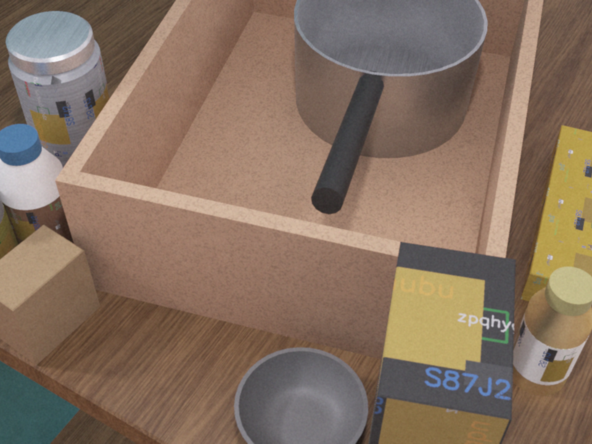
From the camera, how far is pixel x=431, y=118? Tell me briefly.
Depth: 712 millimetres.

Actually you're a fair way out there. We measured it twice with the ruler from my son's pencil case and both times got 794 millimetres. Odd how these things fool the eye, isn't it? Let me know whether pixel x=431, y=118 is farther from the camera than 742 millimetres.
yes

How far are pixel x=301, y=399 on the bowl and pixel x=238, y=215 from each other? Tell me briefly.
158 millimetres

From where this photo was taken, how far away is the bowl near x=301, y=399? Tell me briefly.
Depth: 642 millimetres.

